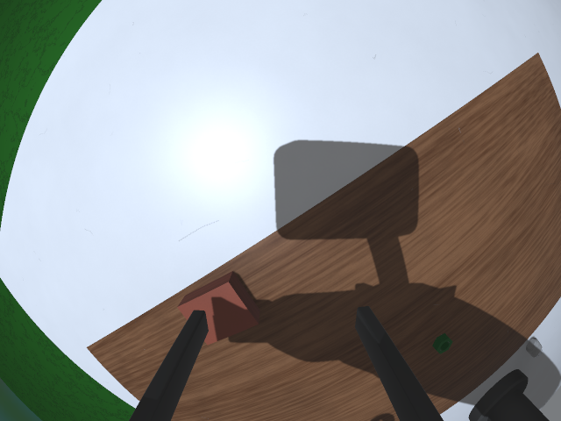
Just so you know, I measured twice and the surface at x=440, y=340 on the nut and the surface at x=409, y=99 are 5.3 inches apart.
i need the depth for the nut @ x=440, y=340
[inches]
4.4
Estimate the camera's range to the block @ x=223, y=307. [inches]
3.8
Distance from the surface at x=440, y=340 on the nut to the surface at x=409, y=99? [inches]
5.3
